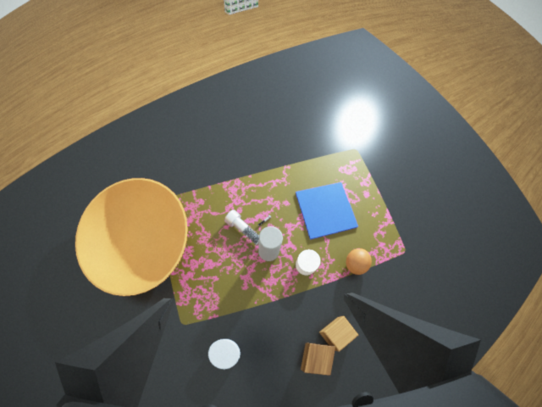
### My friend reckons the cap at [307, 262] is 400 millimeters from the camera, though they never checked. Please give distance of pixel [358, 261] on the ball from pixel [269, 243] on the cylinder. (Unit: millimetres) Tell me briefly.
About 143 millimeters.

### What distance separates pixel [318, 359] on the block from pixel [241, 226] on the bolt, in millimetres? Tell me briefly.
About 235 millimeters, straight-line.

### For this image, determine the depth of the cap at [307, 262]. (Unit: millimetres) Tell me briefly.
Roughly 445 millimeters.

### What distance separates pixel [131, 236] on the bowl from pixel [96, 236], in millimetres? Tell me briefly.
Just about 65 millimeters.

